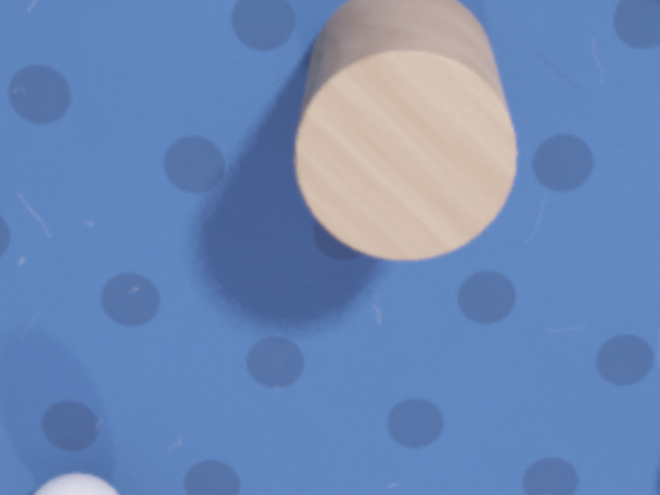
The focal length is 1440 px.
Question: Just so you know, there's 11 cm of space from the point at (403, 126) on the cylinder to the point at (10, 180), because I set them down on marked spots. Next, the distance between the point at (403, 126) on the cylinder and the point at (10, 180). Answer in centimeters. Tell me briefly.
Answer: I get 11 cm.

